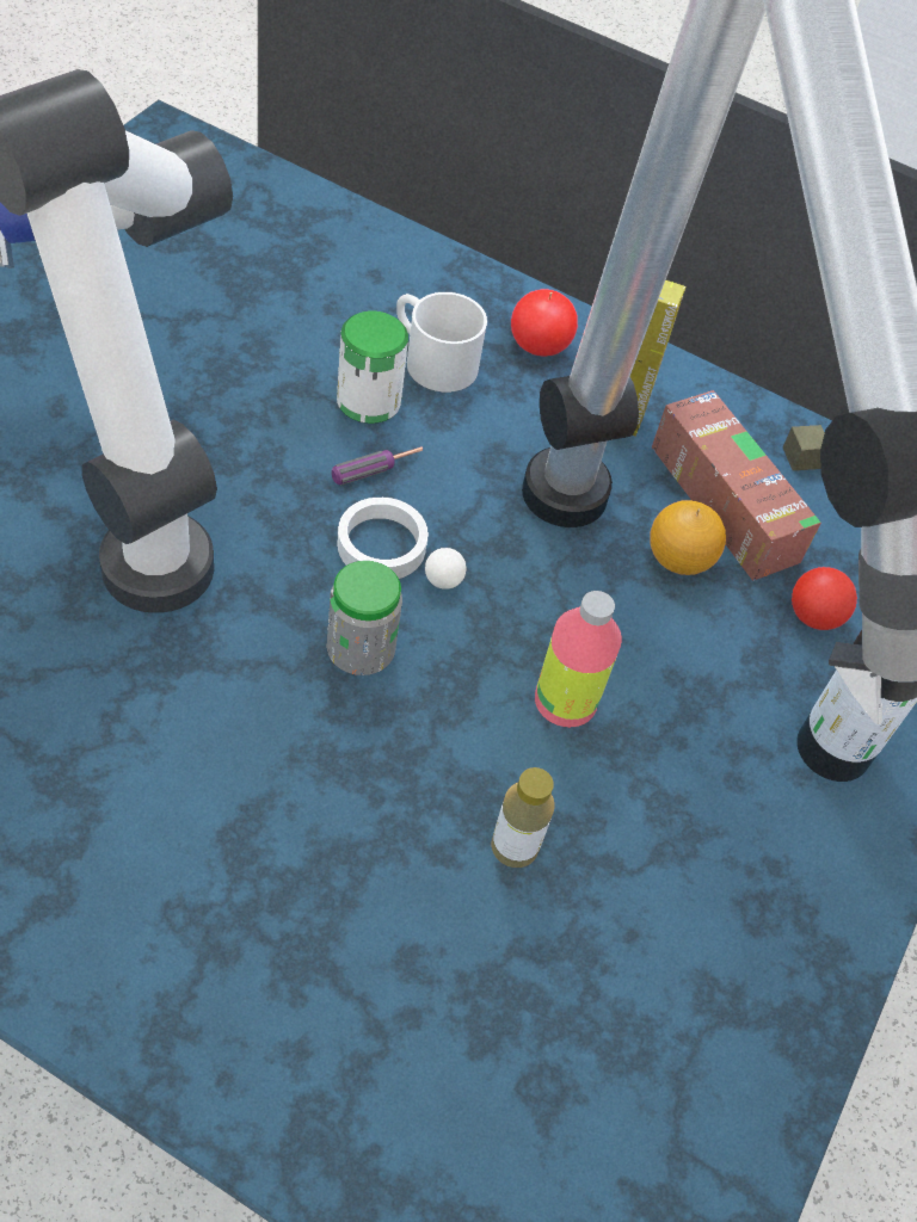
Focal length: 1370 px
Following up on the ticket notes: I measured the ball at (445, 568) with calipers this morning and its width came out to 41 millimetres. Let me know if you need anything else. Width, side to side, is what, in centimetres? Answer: 4.1 cm
